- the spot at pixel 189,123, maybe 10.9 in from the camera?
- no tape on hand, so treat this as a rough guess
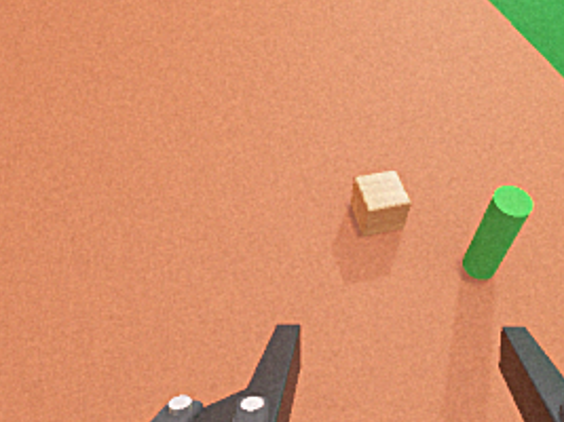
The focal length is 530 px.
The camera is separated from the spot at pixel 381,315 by 14.4 in.
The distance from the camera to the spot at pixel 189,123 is 19 in.
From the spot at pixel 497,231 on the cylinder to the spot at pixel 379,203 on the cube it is 3.4 in.
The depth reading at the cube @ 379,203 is 15.1 in.
